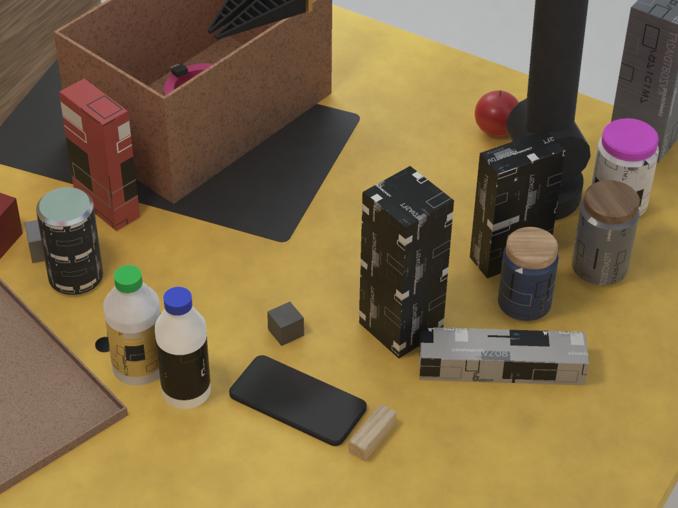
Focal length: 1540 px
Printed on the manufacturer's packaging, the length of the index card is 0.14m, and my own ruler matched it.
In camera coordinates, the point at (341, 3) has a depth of 3.36m.
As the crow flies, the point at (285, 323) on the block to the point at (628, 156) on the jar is 0.46m.
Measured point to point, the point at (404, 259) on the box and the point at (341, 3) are 1.8m apart.
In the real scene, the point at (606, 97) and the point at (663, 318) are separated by 1.39m, point to point.
